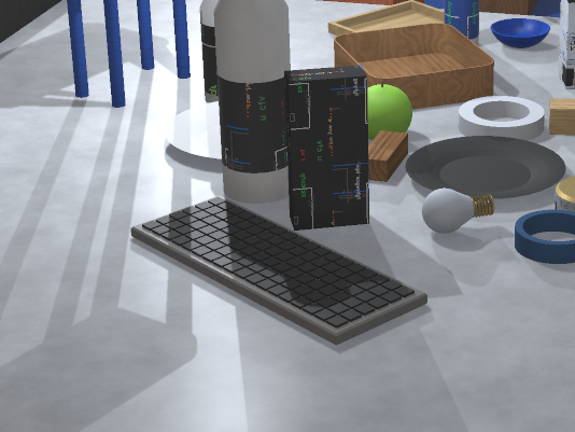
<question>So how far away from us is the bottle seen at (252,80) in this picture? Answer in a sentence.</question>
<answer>Measured from the camera, the bottle seen at (252,80) is 1.95 m away.</answer>
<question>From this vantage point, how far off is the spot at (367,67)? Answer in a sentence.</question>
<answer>The spot at (367,67) has a depth from the camera of 2.43 m.</answer>
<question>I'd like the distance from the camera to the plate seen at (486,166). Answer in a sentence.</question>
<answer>Measured from the camera, the plate seen at (486,166) is 2.08 m away.</answer>
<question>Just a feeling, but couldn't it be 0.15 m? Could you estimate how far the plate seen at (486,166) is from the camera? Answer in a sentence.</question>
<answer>Along the camera's viewing axis, the plate seen at (486,166) is 2.08 m out.</answer>
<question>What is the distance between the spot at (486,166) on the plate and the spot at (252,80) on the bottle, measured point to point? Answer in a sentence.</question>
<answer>Between the spot at (486,166) on the plate and the spot at (252,80) on the bottle, the distance is 0.34 m.</answer>
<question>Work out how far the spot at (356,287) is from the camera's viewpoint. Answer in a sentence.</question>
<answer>The spot at (356,287) sits 1.77 m from the camera.</answer>
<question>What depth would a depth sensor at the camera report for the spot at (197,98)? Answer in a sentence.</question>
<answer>Along the camera's viewing axis, the spot at (197,98) is 2.35 m out.</answer>
